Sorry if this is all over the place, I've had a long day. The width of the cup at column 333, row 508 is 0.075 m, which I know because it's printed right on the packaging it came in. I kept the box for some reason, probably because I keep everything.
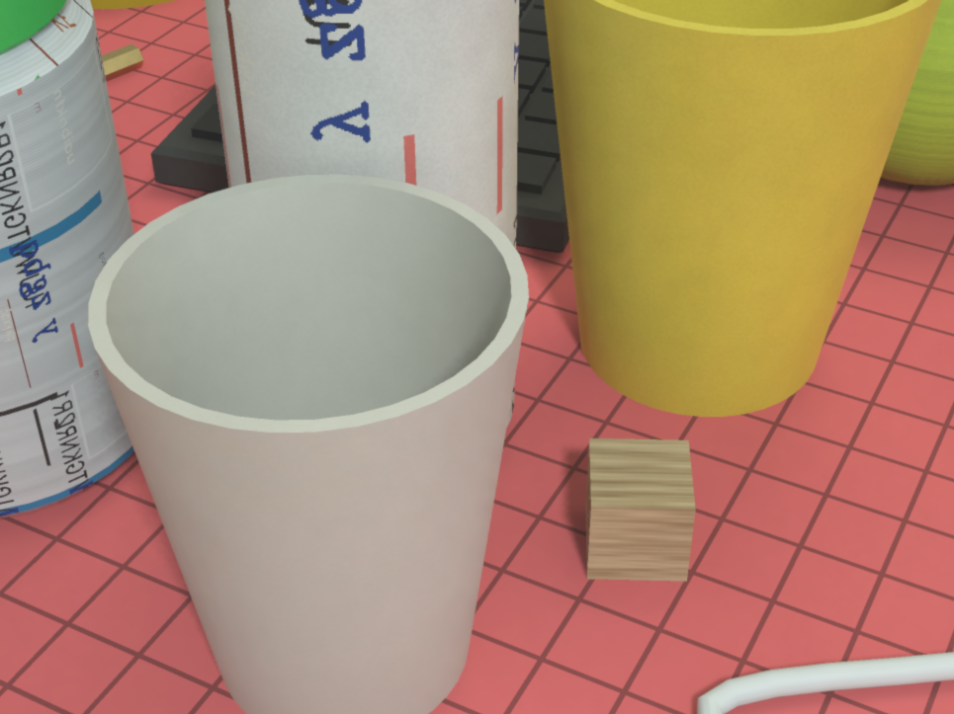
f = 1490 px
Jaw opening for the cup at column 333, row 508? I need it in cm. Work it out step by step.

Physical size = 7.5 cm (given)
No estimate is needed, so the answer is 7.5 cm.
